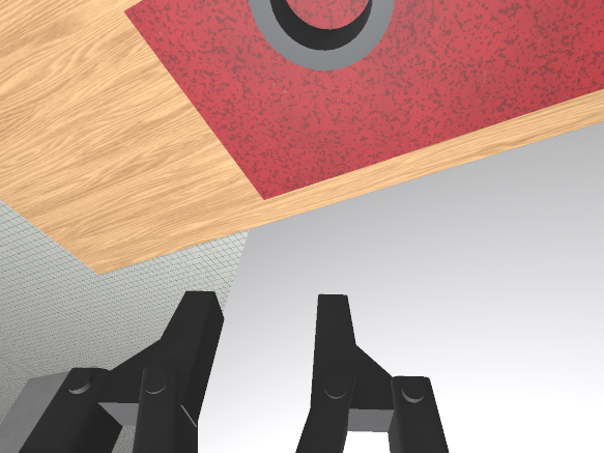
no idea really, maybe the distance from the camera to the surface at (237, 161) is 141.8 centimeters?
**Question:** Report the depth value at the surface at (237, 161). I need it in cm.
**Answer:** 47.4 centimetres.

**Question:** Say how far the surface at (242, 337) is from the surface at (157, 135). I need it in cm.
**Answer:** 49.6 centimetres.

